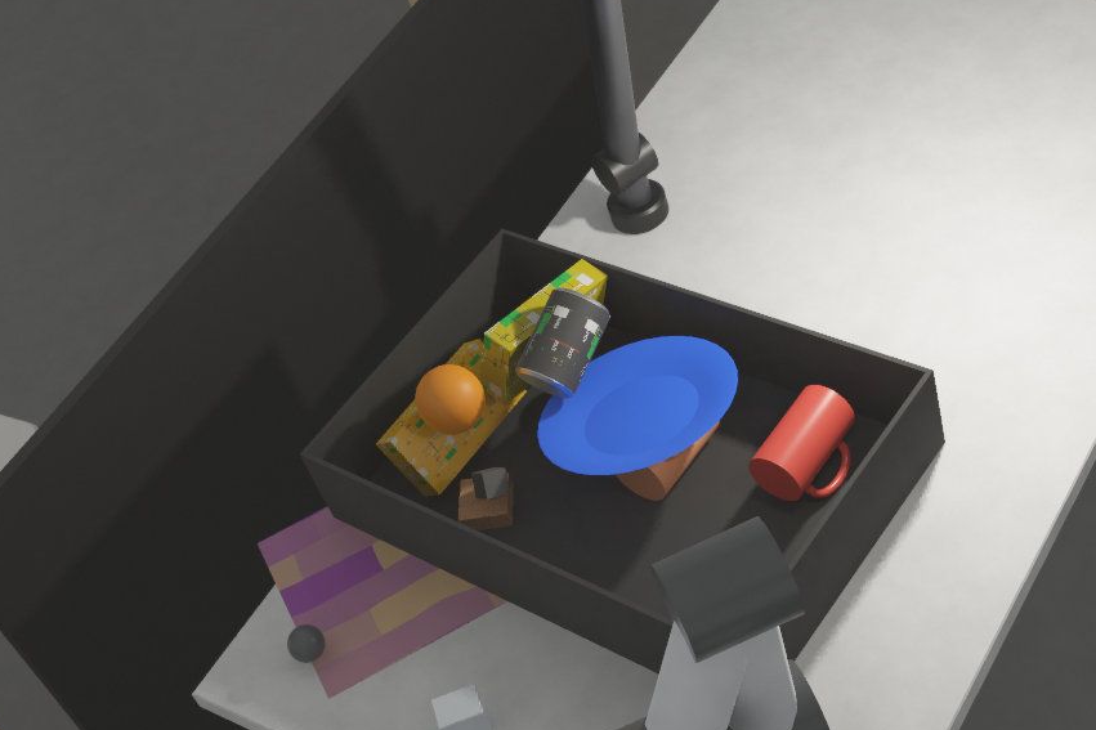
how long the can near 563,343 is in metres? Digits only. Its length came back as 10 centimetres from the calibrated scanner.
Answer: 0.1
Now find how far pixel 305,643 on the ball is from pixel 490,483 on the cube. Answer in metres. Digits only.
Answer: 0.23
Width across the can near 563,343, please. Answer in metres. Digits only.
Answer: 0.06
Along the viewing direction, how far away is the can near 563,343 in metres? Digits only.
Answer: 1.76
